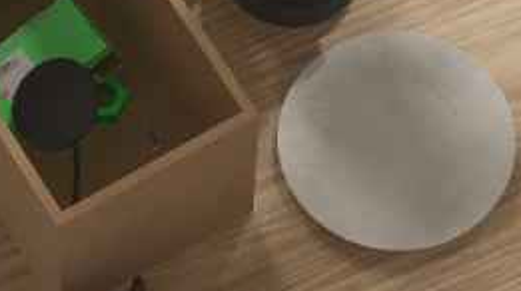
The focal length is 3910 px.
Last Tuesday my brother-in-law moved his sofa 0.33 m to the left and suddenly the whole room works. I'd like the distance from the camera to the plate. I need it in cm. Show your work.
True span ≈ 21.5 cm
Endpoints: (278, 141), (514, 141)
Apparent span = 514 − 278 = 236 px
Depth = focal length × true span ÷ apparent span = 3910 × 21.5 ÷ 236 = 356.2 cm
